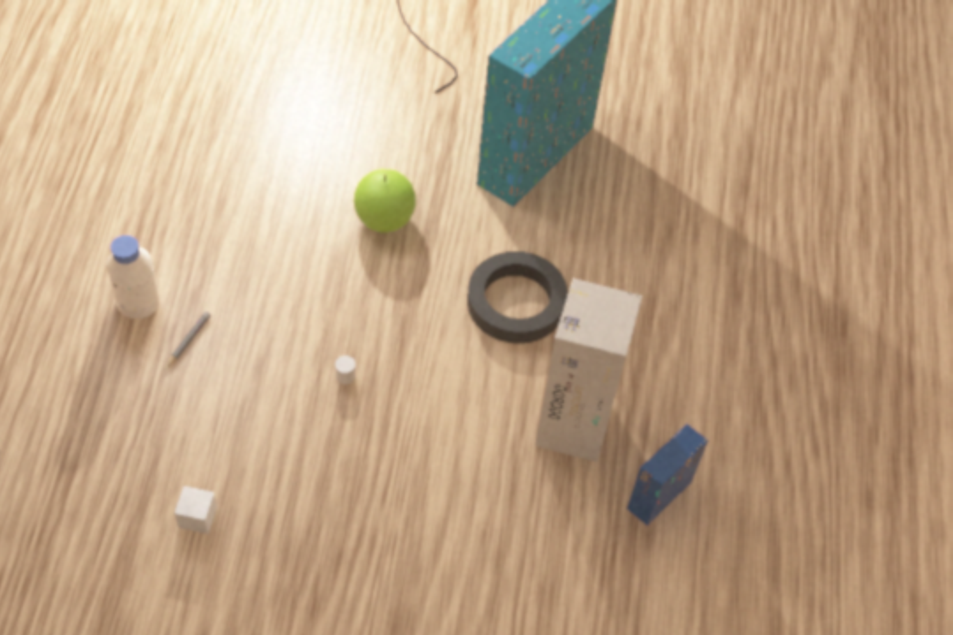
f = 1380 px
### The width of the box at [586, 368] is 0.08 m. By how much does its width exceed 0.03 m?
0.05 m

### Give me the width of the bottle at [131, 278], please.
0.06 m

